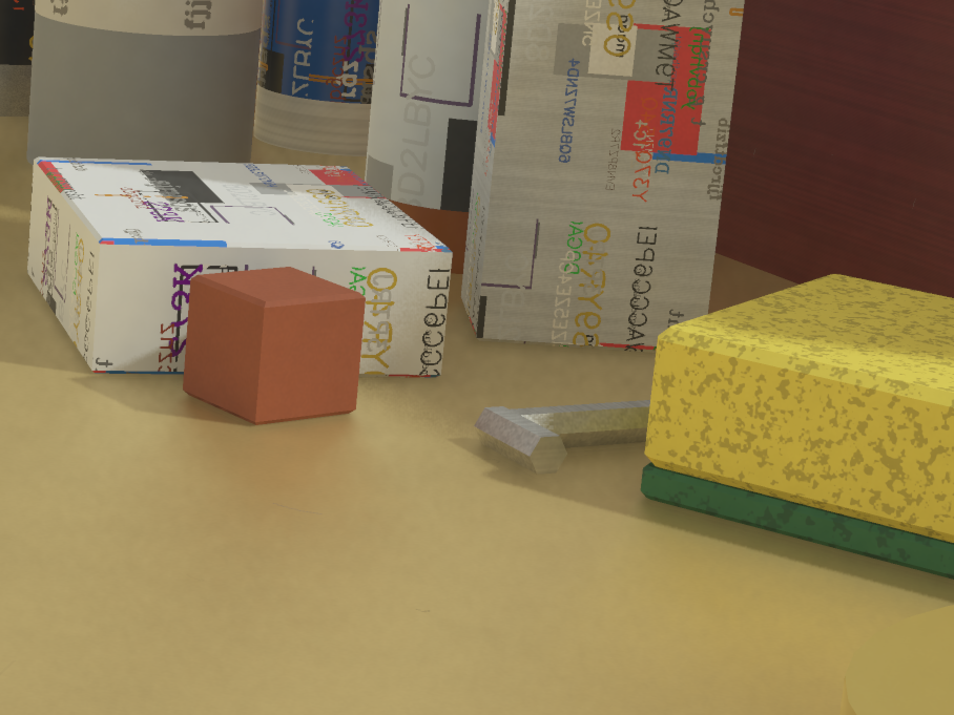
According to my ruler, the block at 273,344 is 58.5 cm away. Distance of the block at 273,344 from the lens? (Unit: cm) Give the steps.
Depth: about 58.5 cm (as stated)
No estimate is needed, so the answer is 58.5 cm.
